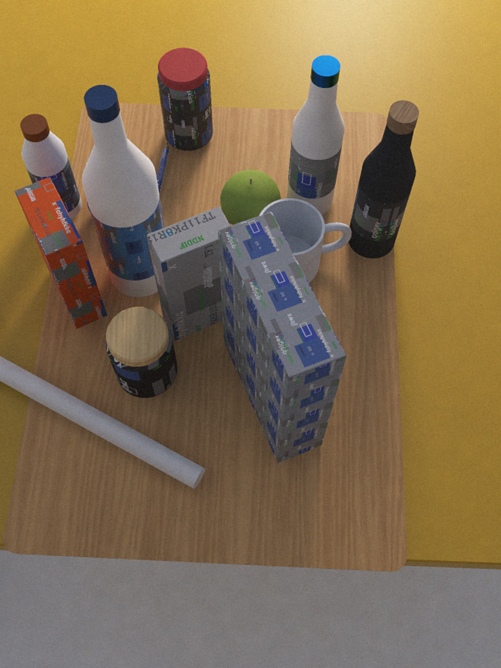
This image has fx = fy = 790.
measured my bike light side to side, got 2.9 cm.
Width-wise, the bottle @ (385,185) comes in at 5.7 cm.
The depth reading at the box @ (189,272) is 81.6 cm.
